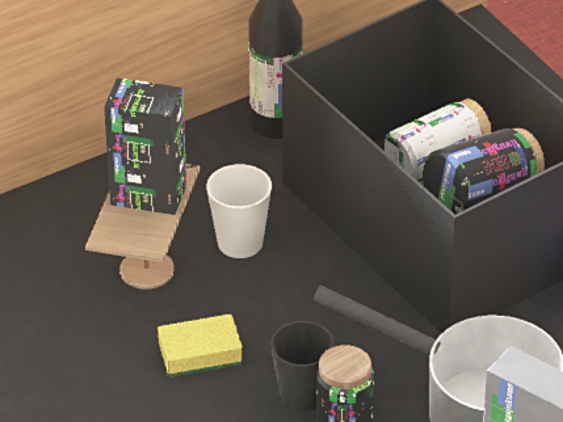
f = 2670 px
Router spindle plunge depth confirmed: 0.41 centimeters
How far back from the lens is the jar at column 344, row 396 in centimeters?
332 centimeters.
